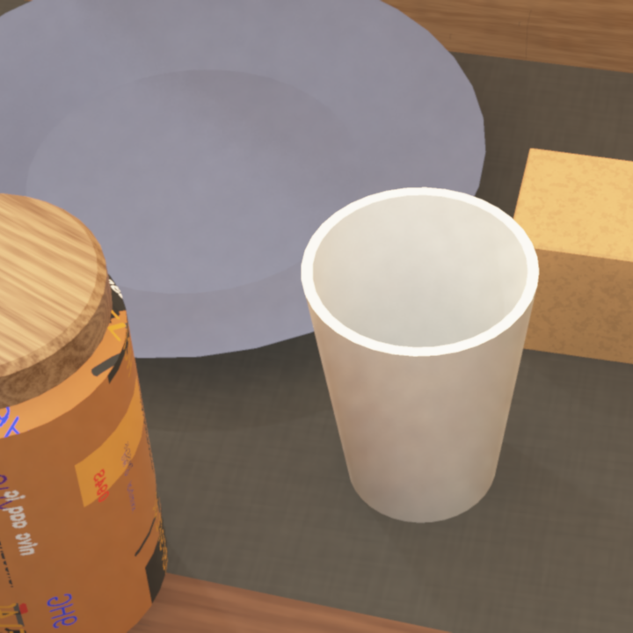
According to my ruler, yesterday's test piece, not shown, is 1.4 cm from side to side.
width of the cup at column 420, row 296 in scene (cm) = 6
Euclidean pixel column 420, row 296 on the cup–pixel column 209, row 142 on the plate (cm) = 15.2
